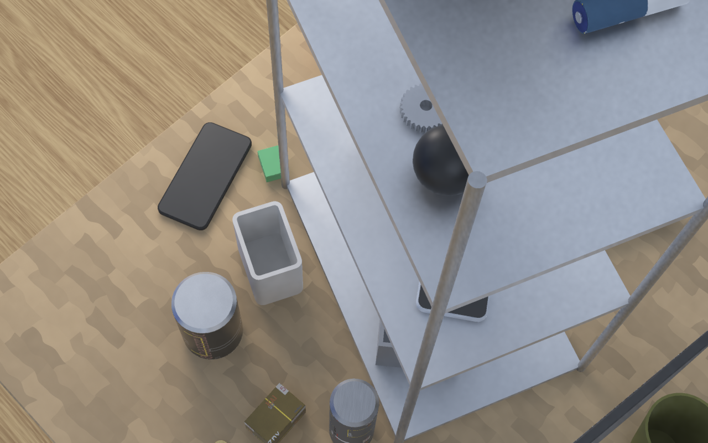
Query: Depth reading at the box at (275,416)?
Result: 1.194m.
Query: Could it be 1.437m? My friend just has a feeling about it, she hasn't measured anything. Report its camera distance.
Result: 1.194m.
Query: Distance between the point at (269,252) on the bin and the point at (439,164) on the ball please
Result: 0.555m.
